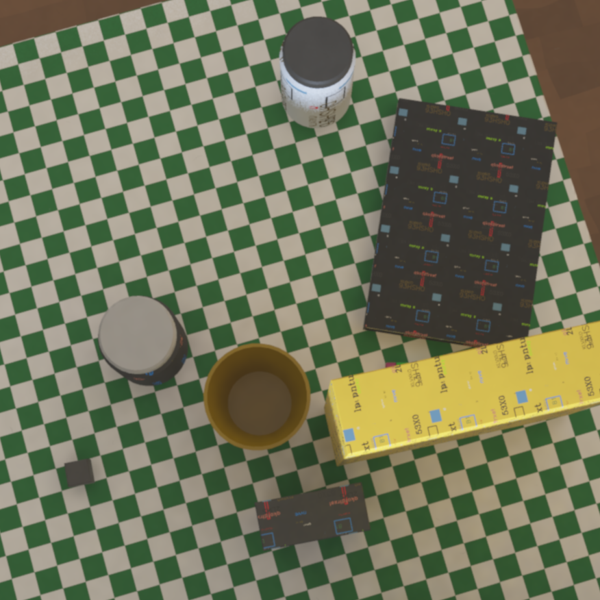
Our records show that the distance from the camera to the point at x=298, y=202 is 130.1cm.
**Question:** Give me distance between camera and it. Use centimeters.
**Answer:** 130.1cm.

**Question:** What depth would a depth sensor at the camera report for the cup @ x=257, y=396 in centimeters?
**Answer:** ~127.2cm.

